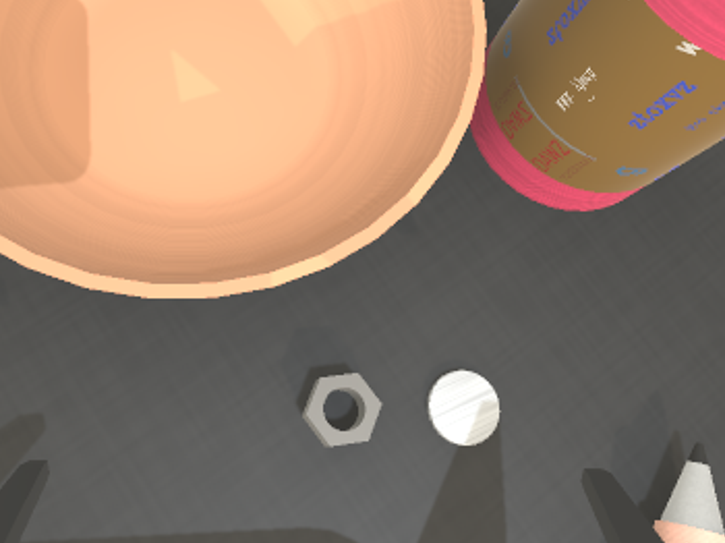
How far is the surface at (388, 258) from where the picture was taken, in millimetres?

190 mm.

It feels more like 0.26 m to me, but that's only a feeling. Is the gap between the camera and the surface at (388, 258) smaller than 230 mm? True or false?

True.

